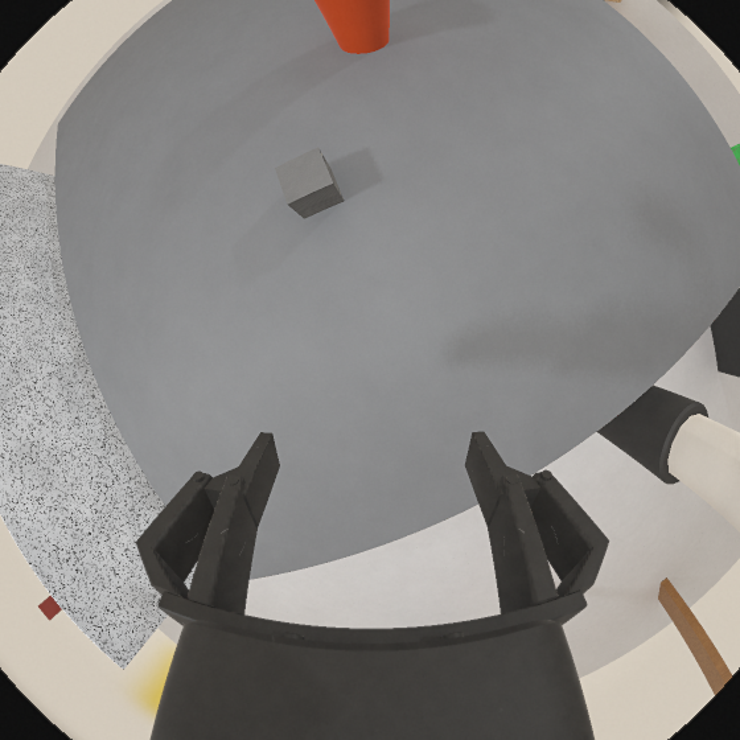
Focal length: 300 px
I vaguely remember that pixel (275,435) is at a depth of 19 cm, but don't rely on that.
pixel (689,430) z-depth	15.2 cm
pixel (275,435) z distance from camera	23.7 cm
